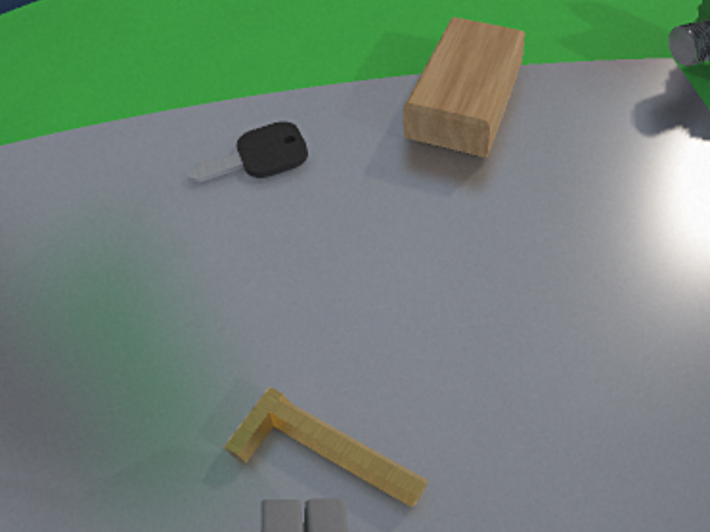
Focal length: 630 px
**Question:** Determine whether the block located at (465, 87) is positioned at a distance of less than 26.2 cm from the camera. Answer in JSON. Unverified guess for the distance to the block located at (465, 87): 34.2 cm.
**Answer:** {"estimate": true}

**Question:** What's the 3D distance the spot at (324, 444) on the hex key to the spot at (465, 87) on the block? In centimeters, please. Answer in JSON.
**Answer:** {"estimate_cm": 12.6}

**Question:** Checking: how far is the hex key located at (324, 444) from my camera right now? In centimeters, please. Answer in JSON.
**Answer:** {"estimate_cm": 14.5}

